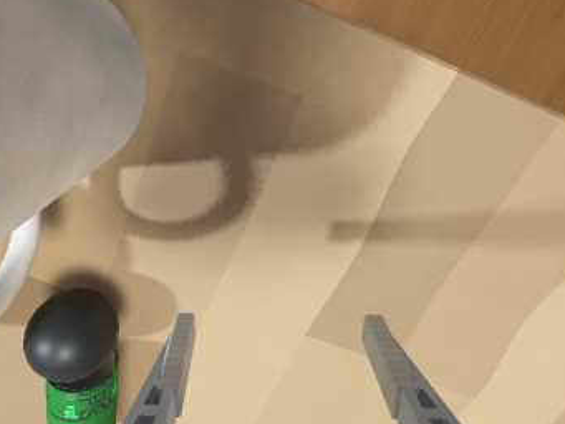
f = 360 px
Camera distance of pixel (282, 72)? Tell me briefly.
Roughly 142 millimeters from the viewpoint.
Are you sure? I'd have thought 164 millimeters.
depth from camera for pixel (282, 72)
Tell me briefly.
About 142 millimeters.
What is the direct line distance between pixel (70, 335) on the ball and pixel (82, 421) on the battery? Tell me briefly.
Around 53 millimeters.
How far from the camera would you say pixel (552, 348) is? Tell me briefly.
About 217 millimeters from the camera.
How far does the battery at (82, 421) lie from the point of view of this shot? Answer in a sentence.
The battery at (82, 421) sits about 170 millimeters away.
